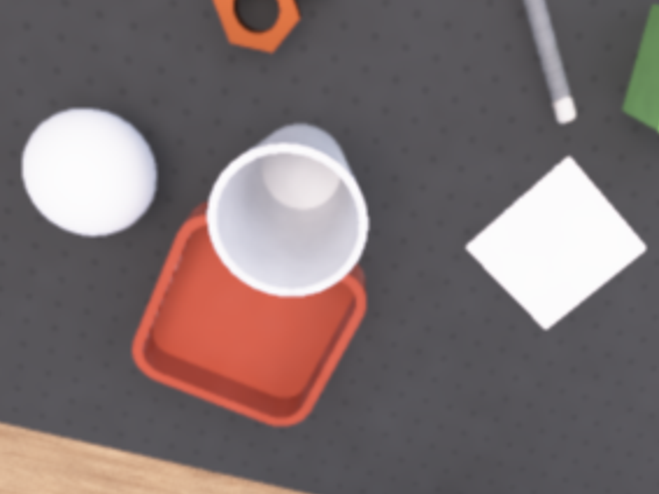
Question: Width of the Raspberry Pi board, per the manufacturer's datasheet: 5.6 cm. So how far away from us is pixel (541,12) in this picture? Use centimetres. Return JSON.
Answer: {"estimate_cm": 39.4}

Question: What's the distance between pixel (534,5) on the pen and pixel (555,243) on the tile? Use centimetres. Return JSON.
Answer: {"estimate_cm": 14.1}

